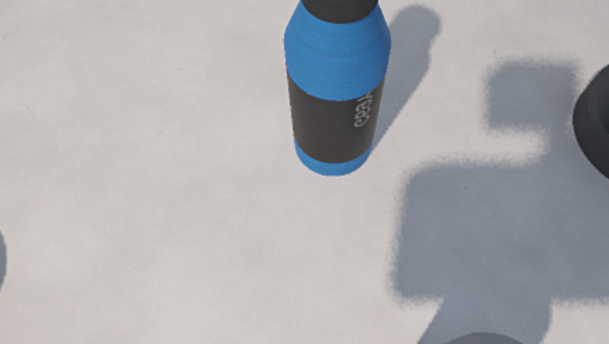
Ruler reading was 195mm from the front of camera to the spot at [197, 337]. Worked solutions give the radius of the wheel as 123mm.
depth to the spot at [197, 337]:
195mm
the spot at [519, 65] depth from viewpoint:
262mm
